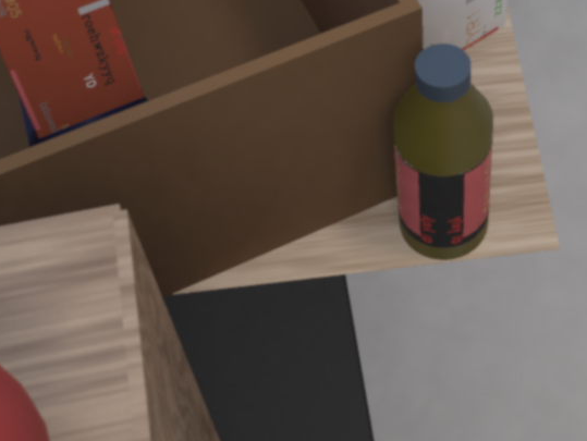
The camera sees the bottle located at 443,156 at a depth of 0.673m.
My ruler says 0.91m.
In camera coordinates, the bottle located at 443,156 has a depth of 0.91m.
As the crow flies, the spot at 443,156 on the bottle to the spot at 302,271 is 0.193m.
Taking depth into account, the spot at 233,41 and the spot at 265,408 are 0.376m apart.
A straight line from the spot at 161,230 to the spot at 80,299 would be 0.369m long.
